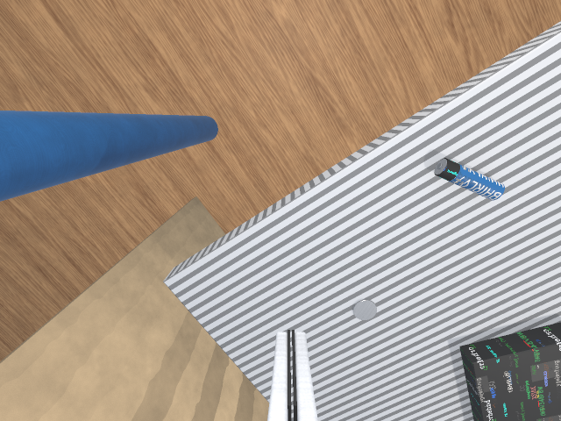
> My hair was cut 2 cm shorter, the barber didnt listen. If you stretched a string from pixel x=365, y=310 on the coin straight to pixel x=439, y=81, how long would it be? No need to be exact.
Looks like 104 cm.
